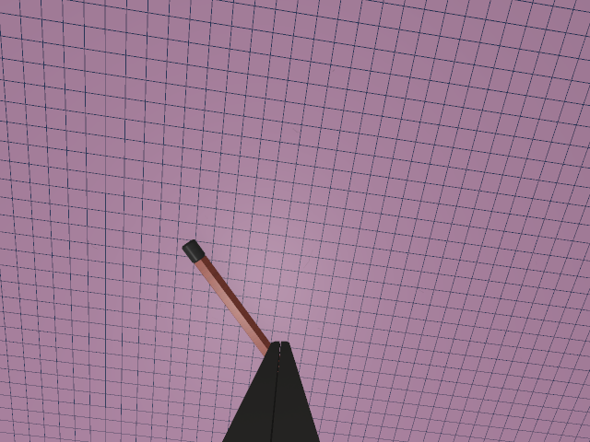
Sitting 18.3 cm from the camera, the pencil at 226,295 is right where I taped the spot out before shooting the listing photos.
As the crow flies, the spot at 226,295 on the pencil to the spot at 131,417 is 13.2 cm.
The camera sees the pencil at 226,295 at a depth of 18.3 cm.
